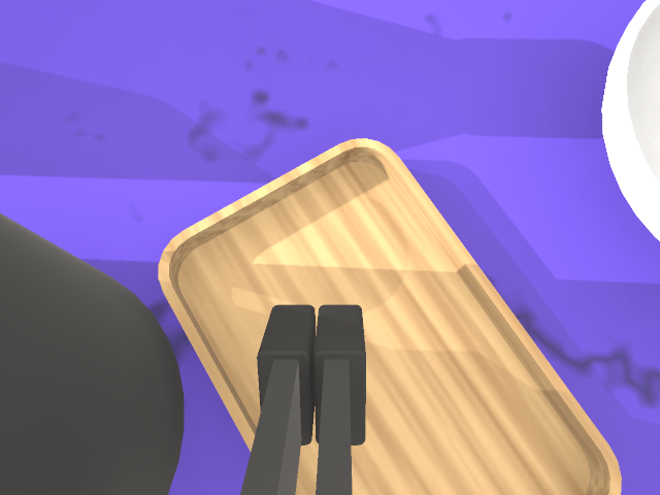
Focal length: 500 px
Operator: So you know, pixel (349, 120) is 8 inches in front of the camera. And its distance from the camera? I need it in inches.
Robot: 8 inches
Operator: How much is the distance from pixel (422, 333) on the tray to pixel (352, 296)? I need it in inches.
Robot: 1.1 inches
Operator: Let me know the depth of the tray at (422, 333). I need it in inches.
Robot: 6.9 inches
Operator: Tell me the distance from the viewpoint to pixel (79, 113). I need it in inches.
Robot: 7.9 inches
